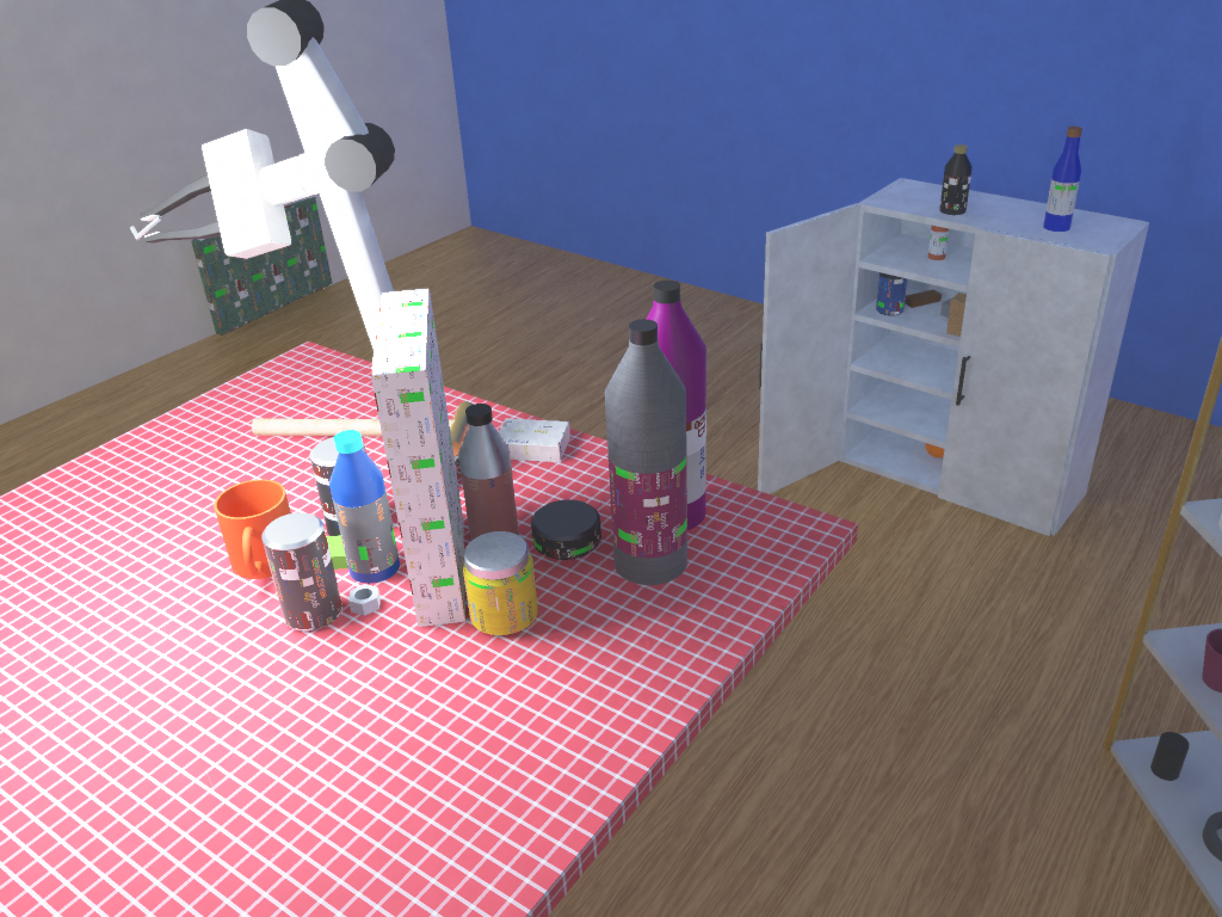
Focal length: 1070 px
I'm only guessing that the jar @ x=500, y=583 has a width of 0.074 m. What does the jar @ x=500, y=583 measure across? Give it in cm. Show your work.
Distance ~ 115.0 cm
Edge pixels: (466, 587), (533, 579)
Size in the image = sqrt((533 - 466)**2 + (587 - 579)**2) = 67 px
True size = distance * size in the image / focal length = 115.0 * 67 / 1070 = 7.2 cm
